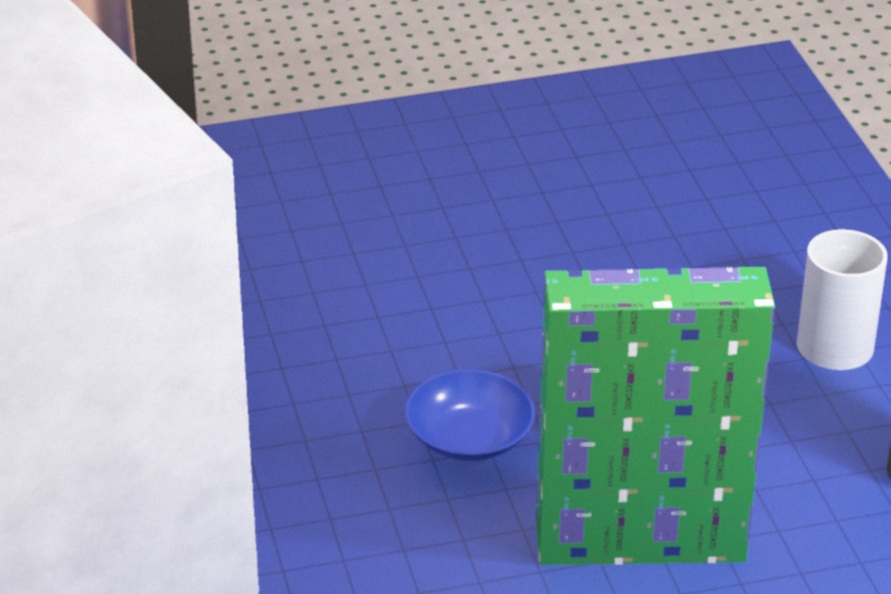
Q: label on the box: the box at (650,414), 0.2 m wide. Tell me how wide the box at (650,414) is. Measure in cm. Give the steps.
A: Physical span = 20.0 cm (as stated)
So the width is 20.0 cm.
